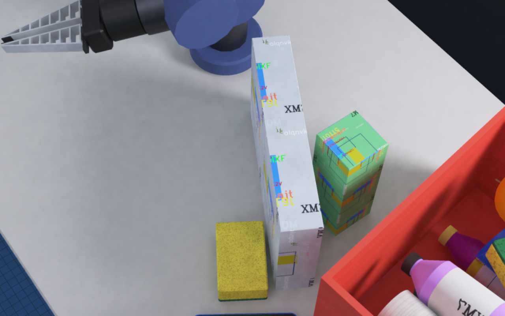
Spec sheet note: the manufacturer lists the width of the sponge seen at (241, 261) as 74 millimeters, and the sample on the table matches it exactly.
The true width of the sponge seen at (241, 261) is 74 millimeters.
